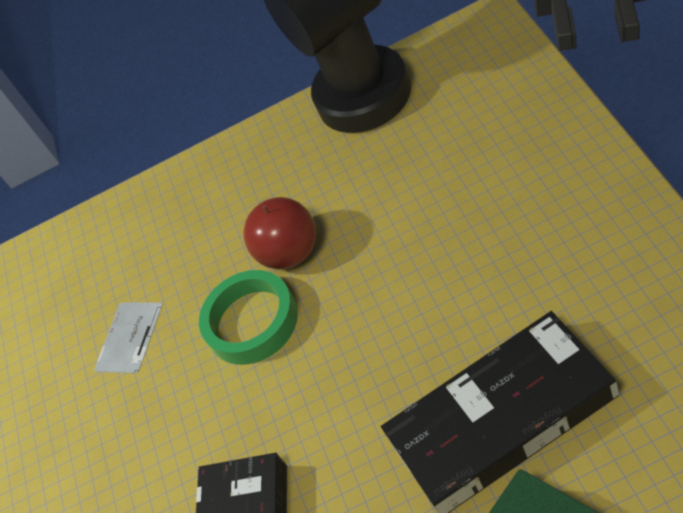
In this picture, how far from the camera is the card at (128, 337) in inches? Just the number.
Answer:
44.2
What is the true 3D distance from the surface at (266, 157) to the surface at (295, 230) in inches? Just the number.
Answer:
7.3
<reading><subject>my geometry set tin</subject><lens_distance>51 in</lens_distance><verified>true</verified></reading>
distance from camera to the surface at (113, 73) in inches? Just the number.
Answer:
118.6
